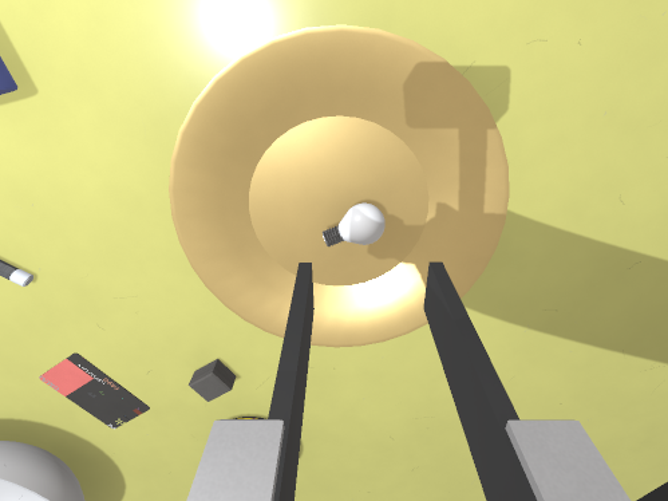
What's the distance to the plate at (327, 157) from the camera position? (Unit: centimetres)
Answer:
23
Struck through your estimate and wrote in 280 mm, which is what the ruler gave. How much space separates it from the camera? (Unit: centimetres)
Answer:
28
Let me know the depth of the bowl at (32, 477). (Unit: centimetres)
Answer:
39.2
